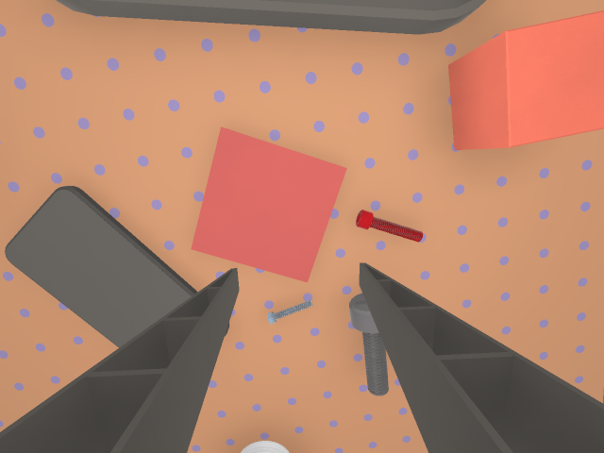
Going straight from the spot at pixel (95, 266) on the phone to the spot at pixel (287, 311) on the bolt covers 136 mm.
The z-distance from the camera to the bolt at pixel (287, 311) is 215 mm.
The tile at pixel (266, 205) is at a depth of 197 mm.
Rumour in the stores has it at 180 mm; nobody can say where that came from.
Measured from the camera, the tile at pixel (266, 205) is 197 mm away.
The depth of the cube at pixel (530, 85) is 140 mm.
